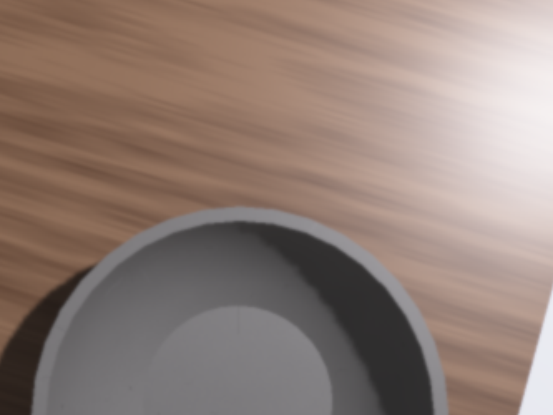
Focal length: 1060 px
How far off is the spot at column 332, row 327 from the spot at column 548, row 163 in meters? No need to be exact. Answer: 0.07 meters
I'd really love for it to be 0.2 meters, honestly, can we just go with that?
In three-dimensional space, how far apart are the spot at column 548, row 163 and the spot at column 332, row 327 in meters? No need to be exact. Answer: 0.07 meters
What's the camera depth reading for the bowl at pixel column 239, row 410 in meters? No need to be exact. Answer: 0.25 meters
